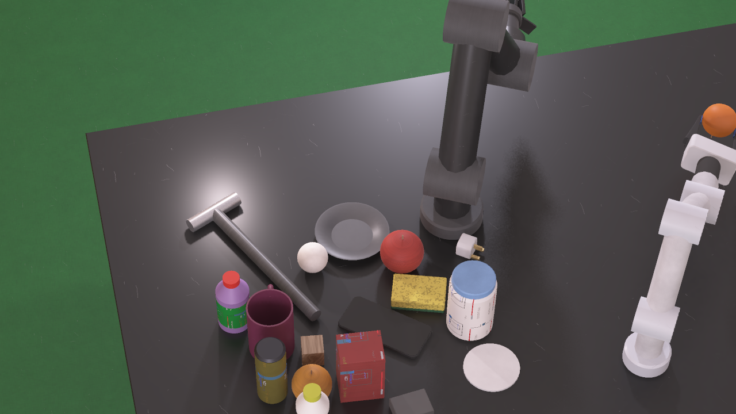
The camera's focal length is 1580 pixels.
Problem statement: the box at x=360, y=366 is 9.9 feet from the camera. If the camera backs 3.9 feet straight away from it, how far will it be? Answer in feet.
13.8 feet
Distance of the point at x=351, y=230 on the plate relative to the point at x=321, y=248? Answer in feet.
about 0.4 feet
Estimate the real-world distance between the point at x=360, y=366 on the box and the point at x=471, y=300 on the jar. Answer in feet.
about 0.9 feet
